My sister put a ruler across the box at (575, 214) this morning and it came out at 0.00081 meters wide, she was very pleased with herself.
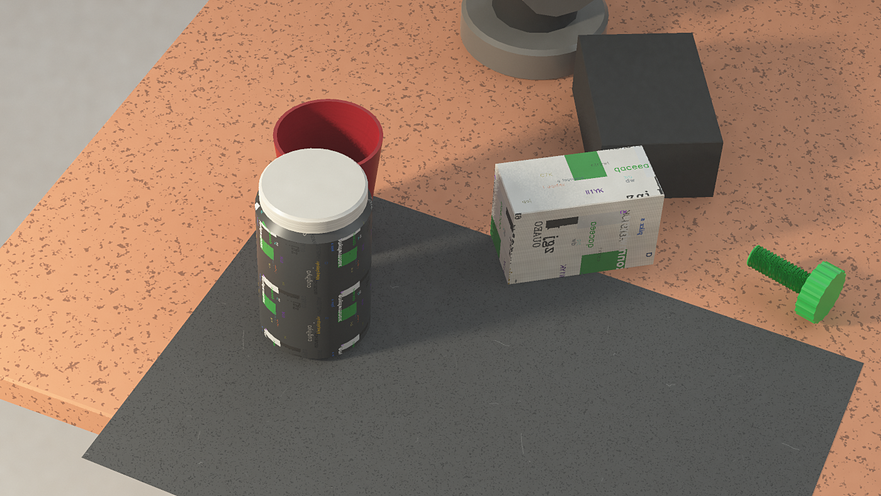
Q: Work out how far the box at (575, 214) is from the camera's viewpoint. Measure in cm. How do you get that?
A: 0.00081 meters can't be right, so I'll go by the picture.
Physical size: about 9.8 cm
Edge pixels: (569, 154), (584, 273)
Size in pixels = sqrt((584 - 569)^2 + (273 - 154)^2) = 120 px
Focal length: about 1860 px
Distance from the camera = focal length * physical size / size in pixels = 1860 * 9.8 / 120 = 151.9 cm
